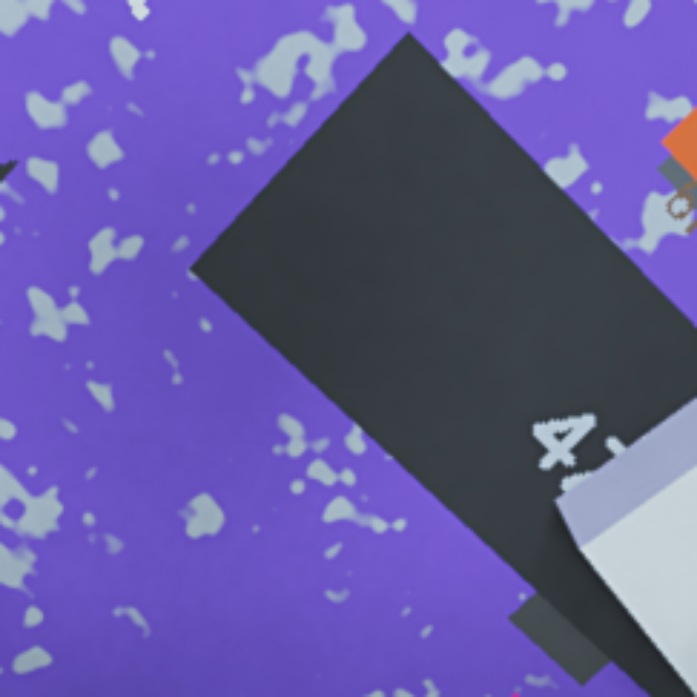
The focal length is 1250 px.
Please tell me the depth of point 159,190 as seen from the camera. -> 17.9cm.
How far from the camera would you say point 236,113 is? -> 17.7cm.
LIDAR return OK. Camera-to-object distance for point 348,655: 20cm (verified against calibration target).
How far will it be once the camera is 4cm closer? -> 16cm.
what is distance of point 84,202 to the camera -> 18.4cm.
